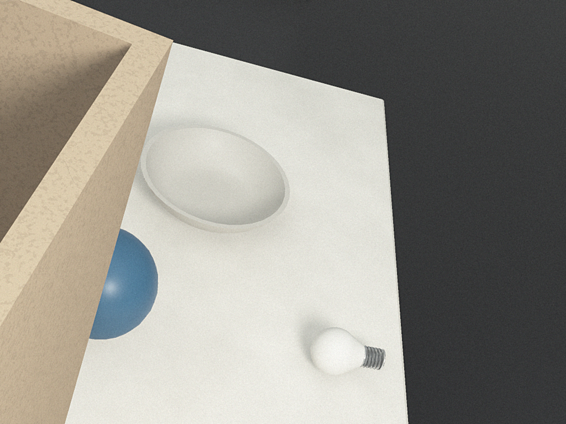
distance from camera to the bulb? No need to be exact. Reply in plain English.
57 cm.
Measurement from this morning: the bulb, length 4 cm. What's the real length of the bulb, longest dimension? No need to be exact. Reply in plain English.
It's 4 cm long.
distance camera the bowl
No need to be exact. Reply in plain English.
It's 66 cm away.
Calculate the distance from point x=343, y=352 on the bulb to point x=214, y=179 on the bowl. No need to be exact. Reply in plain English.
Straight line: 15 cm.
